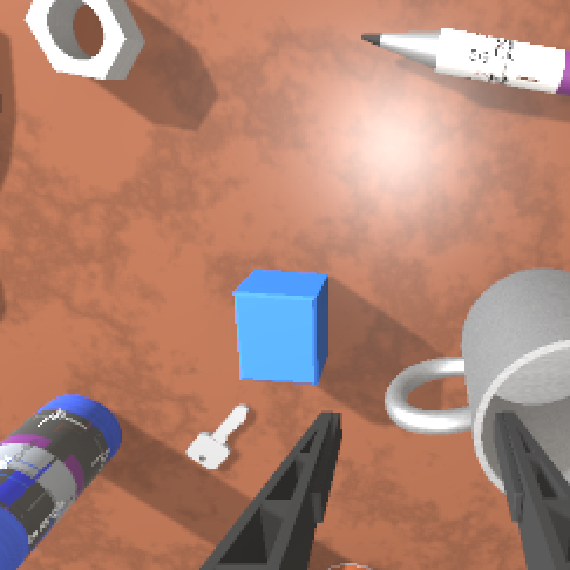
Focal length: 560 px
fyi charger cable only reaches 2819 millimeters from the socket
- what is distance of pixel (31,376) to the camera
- 336 millimeters
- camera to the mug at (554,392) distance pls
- 264 millimeters
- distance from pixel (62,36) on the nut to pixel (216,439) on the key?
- 197 millimeters
